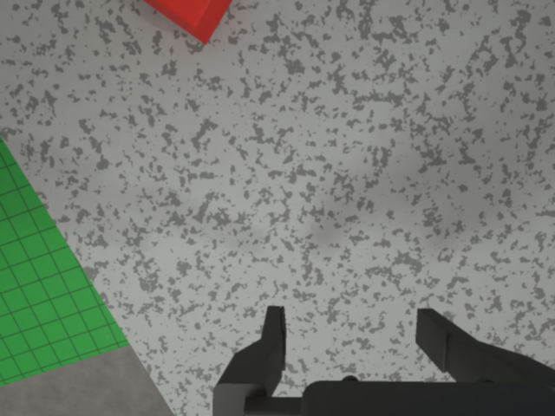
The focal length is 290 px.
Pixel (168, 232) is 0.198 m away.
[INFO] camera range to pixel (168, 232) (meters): 0.198
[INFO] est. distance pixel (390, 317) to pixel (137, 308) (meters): 0.18
